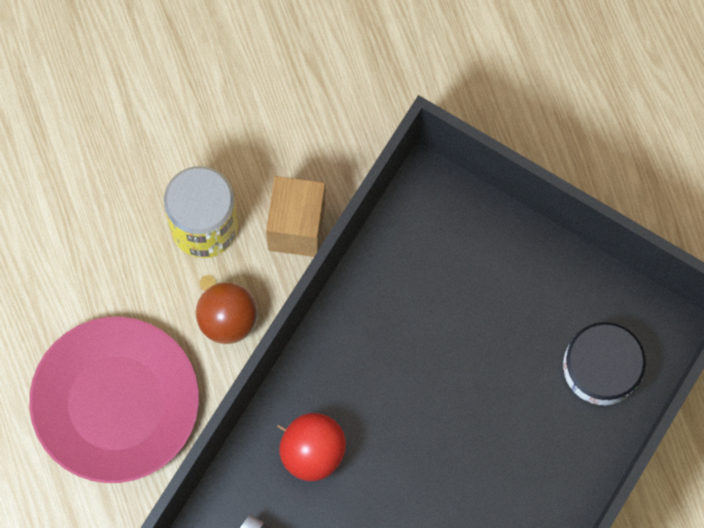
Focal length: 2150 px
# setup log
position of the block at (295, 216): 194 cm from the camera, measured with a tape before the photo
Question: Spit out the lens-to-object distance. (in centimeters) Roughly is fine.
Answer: The depth is 194 cm.

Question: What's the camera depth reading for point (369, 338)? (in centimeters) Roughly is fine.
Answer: 198 cm.

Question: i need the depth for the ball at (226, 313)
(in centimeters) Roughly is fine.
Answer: Depth: 193 cm.

